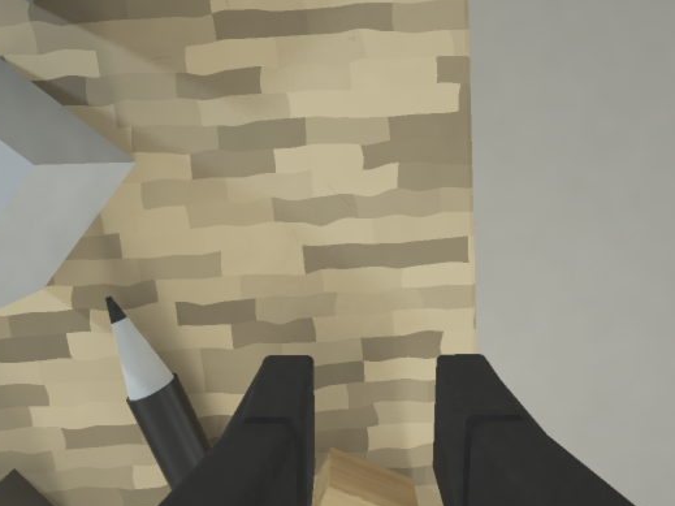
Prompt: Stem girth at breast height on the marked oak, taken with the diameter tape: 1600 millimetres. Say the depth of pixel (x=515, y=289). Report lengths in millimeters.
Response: around 1101 millimetres

